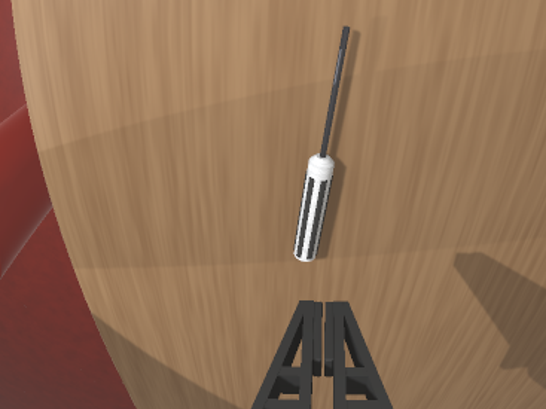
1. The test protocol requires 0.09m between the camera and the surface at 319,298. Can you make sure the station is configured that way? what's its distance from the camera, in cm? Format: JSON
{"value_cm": 27.3}
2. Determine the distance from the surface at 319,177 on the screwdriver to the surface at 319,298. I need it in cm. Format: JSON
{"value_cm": 10}
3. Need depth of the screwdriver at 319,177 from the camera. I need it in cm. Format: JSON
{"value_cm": 20.5}
